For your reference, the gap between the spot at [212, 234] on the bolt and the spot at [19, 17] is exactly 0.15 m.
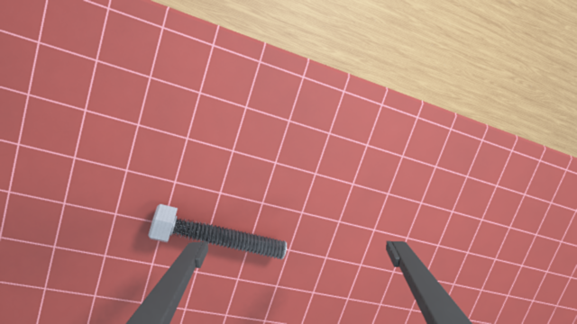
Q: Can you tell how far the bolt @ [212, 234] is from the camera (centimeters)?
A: 21.1
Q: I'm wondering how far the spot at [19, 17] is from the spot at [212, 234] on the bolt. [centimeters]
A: 15
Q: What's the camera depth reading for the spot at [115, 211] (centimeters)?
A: 21
